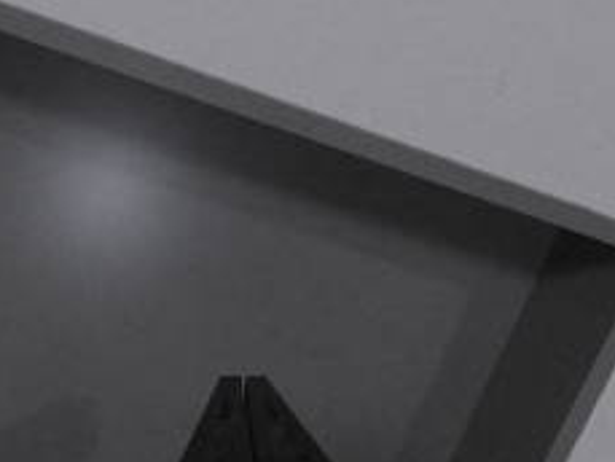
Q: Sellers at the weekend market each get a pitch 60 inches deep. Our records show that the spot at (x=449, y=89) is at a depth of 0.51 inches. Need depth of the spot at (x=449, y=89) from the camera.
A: That 0.51 inches doesn't fit this picture. I'd estimate 7.6 inches.
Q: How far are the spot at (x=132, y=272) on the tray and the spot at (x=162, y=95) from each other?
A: 2 inches
